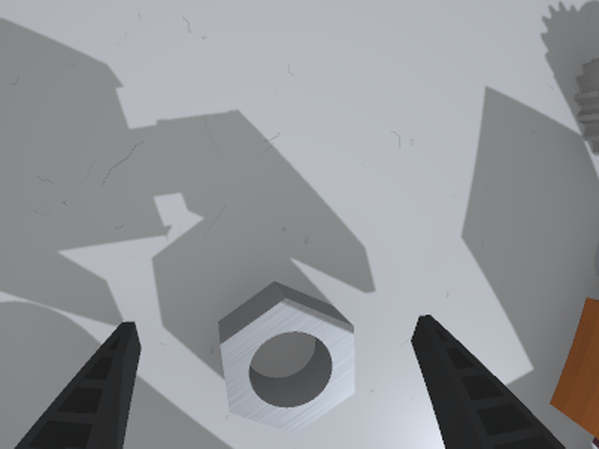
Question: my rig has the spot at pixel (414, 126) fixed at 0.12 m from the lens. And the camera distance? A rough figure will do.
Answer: 0.12 m

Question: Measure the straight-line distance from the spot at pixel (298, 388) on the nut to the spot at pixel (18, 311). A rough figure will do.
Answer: 0.09 m

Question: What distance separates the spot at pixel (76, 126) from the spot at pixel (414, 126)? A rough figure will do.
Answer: 0.1 m

